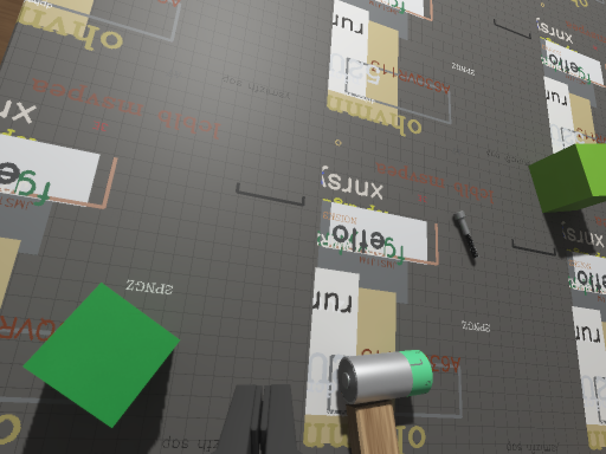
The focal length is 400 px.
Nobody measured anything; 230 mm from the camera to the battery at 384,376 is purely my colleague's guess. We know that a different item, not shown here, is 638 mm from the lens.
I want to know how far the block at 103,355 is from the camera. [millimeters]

roughly 165 mm

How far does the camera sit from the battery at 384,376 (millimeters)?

roughly 226 mm

